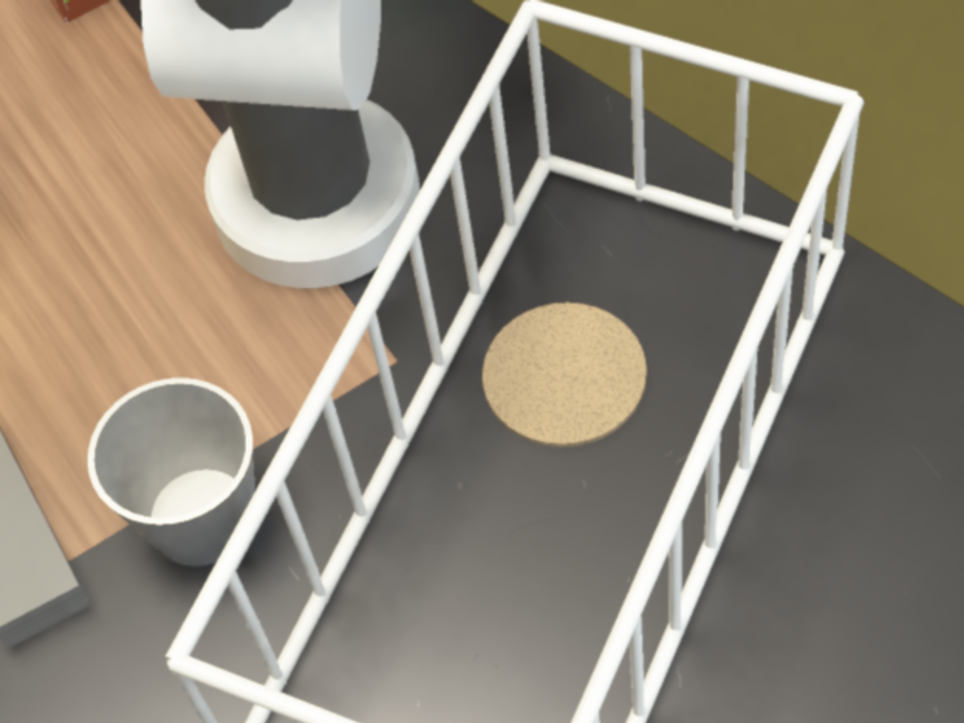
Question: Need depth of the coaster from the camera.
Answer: 1.088 metres.

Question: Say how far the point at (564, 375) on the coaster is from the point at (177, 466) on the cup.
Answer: 0.218 metres.

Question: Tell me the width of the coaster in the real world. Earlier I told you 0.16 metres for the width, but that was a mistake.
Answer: 0.09 metres.

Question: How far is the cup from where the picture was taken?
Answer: 1.068 metres.

